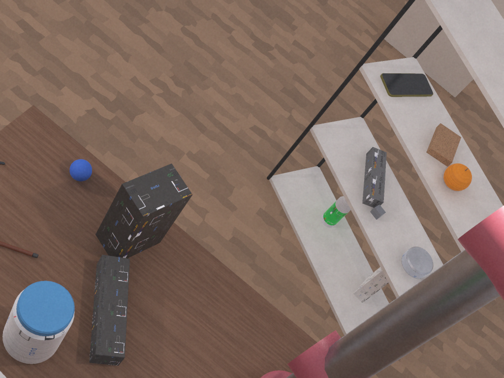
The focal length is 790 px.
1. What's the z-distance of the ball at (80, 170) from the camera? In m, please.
1.401
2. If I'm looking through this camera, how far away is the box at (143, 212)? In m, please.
1.238
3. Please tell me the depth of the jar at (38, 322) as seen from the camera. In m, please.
1.135
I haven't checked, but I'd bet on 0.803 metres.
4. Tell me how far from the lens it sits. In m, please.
1.135
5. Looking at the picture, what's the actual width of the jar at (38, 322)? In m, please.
0.085
